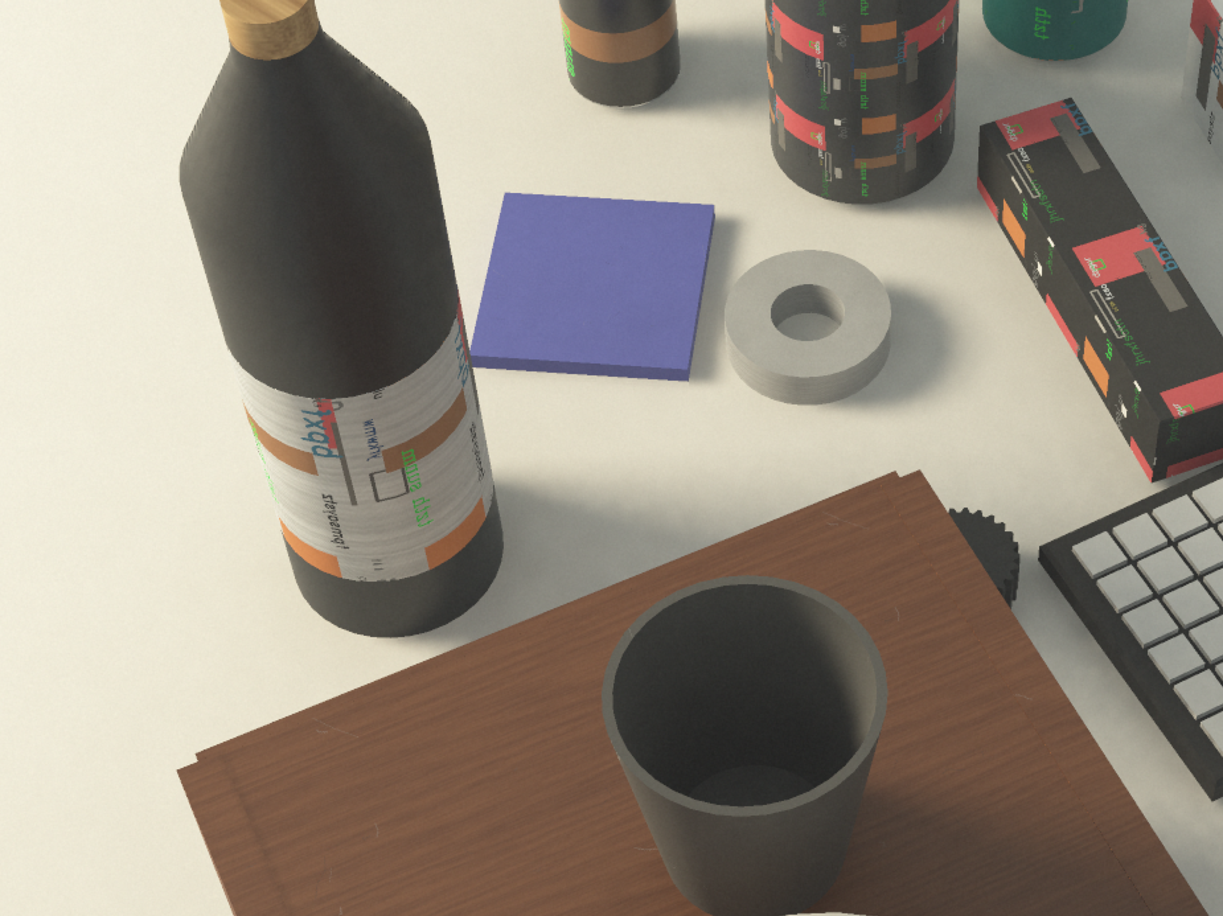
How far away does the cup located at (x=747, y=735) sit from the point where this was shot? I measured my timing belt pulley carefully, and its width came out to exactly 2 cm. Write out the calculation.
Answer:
Real size ≈ 7.5 cm
Opposite edges: (602, 706), (865, 780)
Size in pixels = √((865 − 602)² + (780 − 706)²) = 273 px
Focal length ≈ 2800 px
Distance = focal length × real size ÷ size in pixels = 2800 × 7.5 ÷ 273 = 76.9 cm
